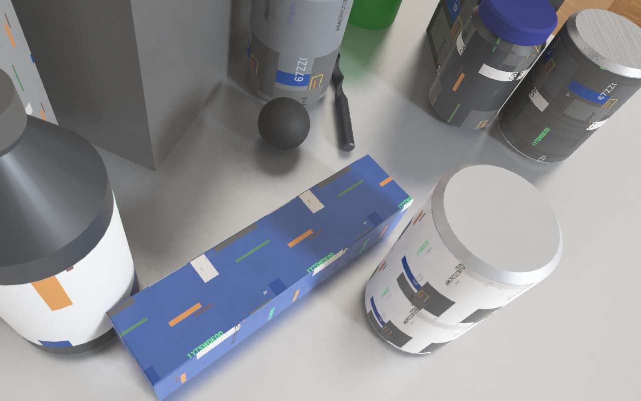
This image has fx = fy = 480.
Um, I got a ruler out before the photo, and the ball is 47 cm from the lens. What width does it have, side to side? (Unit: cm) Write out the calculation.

Depth = 47.0 cm (your figure)
Endpoints: (258, 123), (310, 123)
Size in the image = 310 - 258 = 52 px
Physical size = depth × size in the image / focal length = 47.0 × 52 / 480 = 5.1 cm
